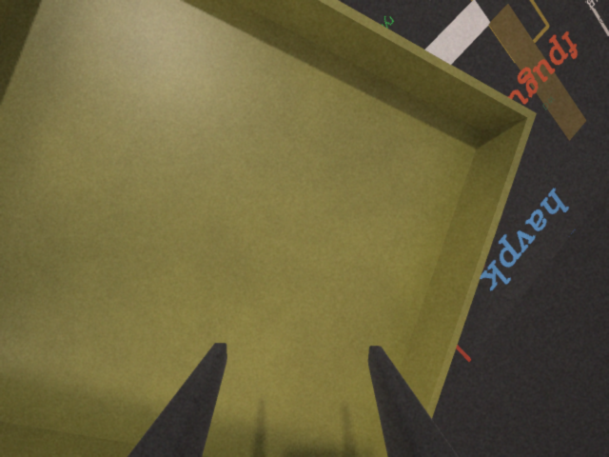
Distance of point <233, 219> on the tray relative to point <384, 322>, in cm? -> 12.7
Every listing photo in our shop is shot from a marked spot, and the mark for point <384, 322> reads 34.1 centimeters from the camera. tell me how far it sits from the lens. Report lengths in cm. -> 34.1
